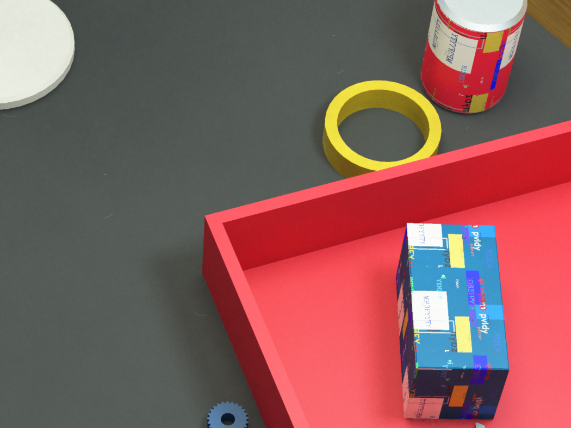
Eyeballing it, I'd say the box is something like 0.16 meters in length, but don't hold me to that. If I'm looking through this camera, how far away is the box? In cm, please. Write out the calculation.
Physical size ≈ 14.4 cm
Endpoints: (446, 224), (458, 419)
Size in pixels = sqrt((458 - 446)^2 + (419 - 224)^2) = 195 px
Focal length ≈ 1740 px
Depth = focal length * physical size / size in pixels = 1740 * 14.4 / 195 = 128.5 cm
